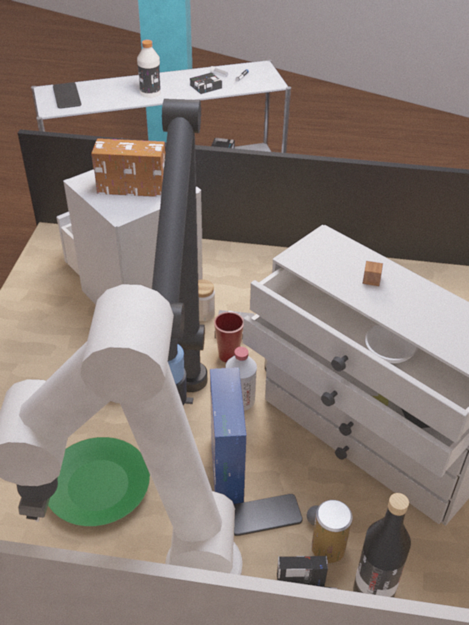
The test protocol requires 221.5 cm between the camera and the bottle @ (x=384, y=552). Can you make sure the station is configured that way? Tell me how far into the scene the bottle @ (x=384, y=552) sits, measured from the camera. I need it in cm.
124.7
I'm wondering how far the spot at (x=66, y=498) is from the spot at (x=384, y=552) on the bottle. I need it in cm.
65.6
